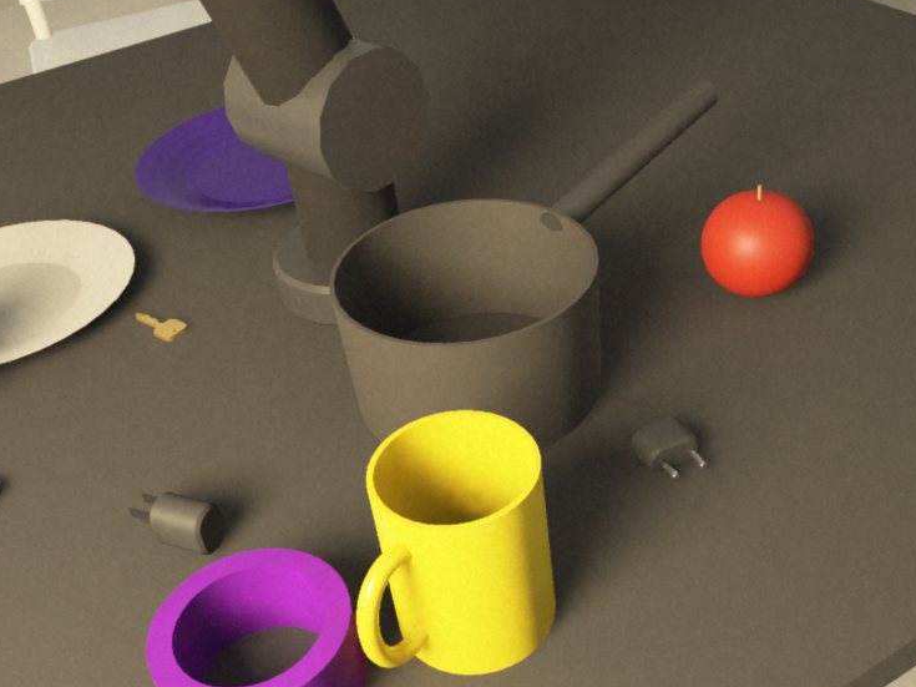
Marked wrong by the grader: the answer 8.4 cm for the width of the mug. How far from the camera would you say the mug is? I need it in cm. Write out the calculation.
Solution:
Physical size ≈ 8.5 cm
Edges: (378, 536), (549, 548)
Size in the image = √((549 - 378)² + (548 - 536)²) = 171 px
Focal length ≈ 1120 px
Depth = focal length · physical size / size in the image = 1120 · 8.5 / 171 = 55.7 cm
